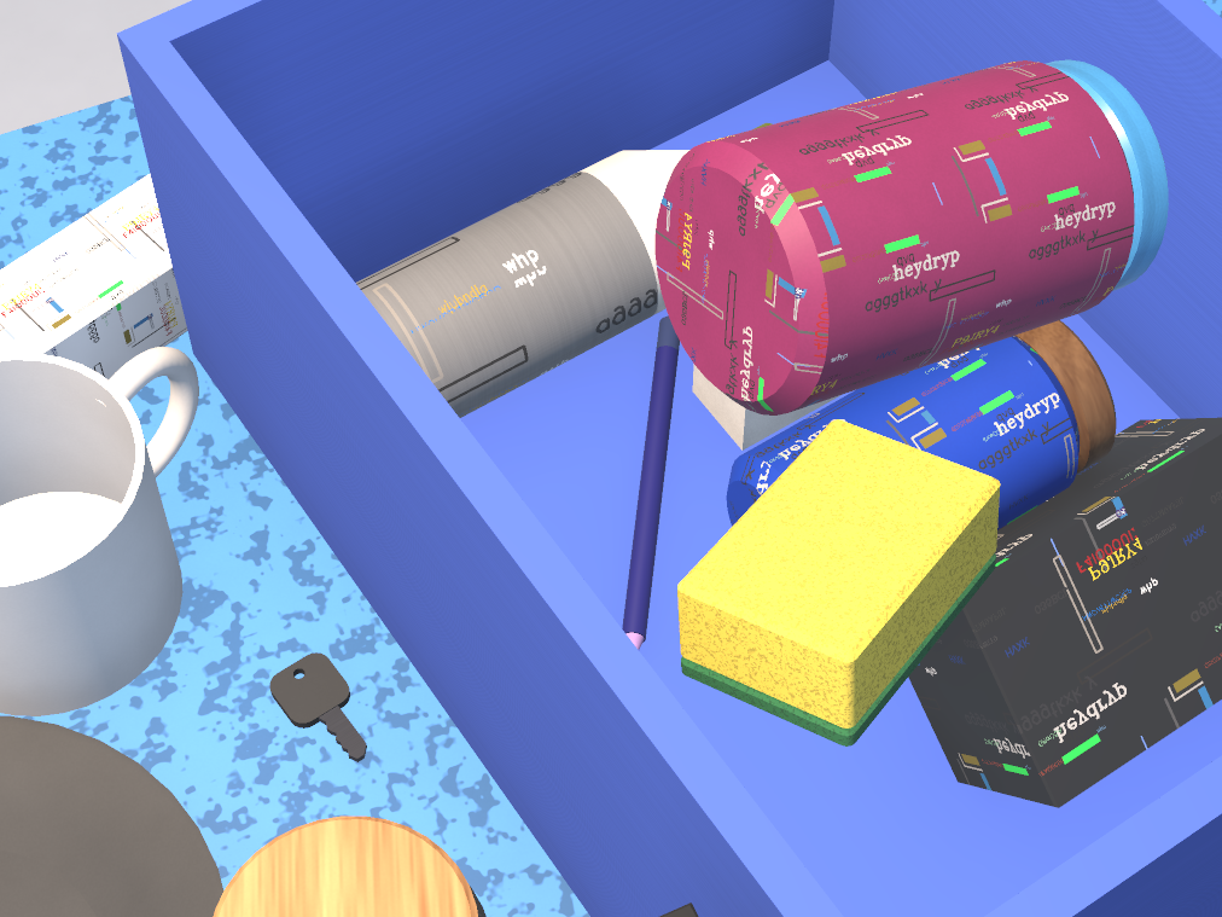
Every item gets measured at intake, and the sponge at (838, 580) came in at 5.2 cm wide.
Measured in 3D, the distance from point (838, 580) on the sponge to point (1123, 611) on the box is 11.3 cm.
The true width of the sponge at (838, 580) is 5.2 cm.
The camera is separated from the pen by 69.8 cm.
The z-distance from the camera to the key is 66 cm.
